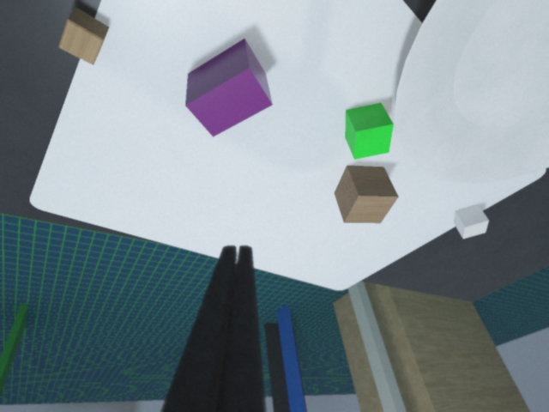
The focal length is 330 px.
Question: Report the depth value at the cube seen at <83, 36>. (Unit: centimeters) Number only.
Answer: 19.5

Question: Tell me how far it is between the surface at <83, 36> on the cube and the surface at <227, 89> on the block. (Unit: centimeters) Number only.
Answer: 8.9

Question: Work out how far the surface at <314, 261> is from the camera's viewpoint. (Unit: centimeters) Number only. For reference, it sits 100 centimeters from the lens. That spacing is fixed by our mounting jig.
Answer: 100

